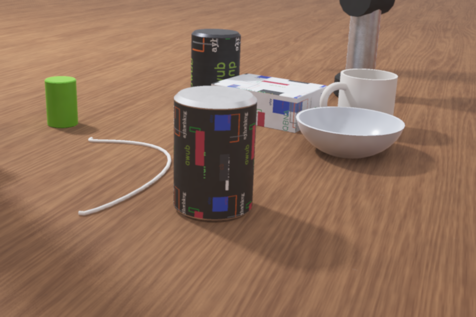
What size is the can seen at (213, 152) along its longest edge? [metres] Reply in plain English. Approximately 0.125 metres.
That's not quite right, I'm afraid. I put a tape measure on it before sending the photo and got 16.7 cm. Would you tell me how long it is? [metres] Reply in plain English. You said it's 0.167 metres.
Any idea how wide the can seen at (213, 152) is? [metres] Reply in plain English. 0.096 metres wide.
